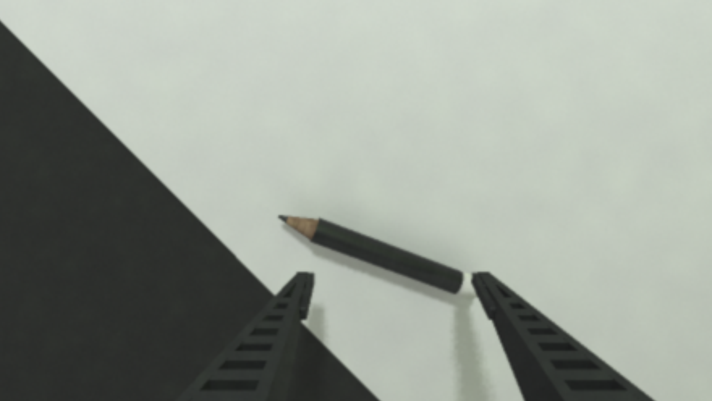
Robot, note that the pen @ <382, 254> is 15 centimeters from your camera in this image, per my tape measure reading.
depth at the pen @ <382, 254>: 15 centimeters
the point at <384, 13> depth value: 12 centimeters
